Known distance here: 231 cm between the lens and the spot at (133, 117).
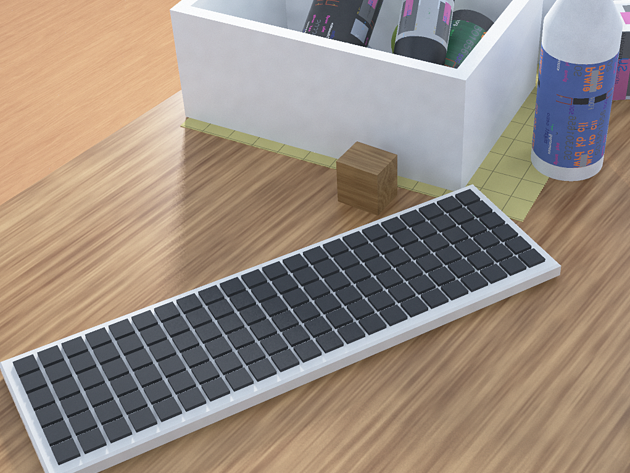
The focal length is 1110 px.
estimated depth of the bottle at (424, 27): 88 cm.
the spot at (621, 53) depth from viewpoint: 96 cm.
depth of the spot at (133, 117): 231 cm.
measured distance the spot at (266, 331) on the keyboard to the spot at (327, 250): 9 cm.
